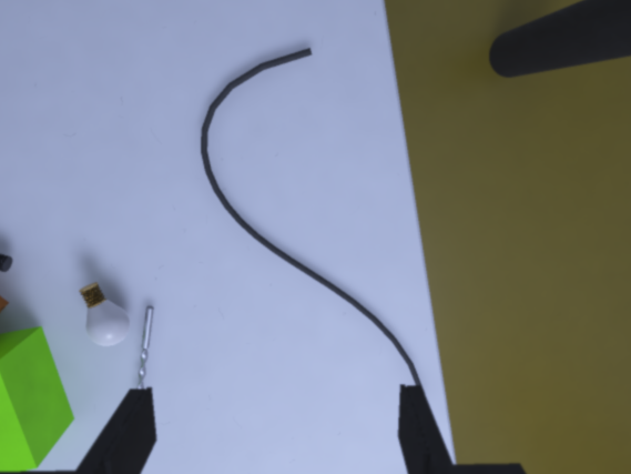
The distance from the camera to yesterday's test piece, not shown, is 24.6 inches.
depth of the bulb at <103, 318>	13.6 inches
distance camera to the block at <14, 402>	13 inches
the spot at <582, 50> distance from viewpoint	27 inches
